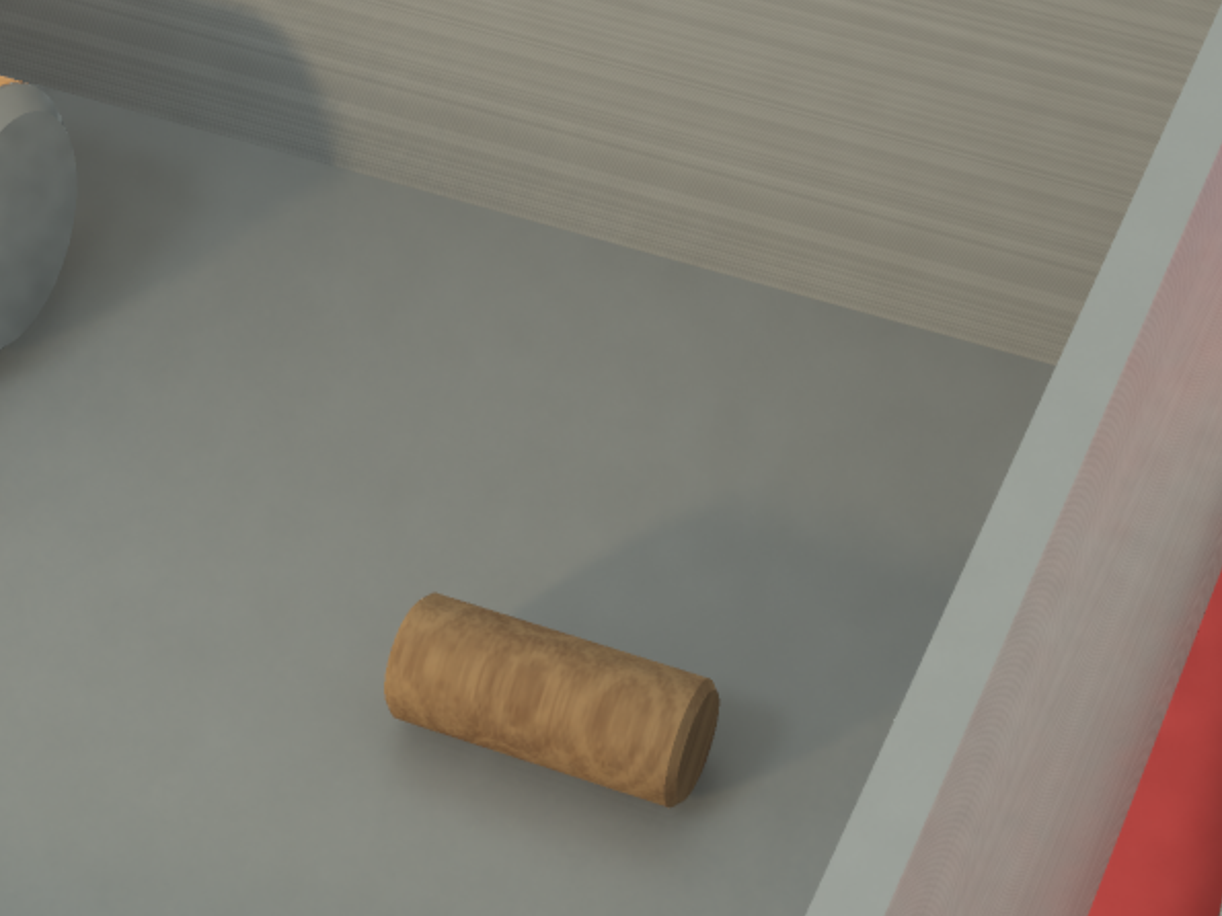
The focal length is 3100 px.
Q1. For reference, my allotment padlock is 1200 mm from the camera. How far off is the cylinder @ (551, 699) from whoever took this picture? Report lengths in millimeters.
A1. 503

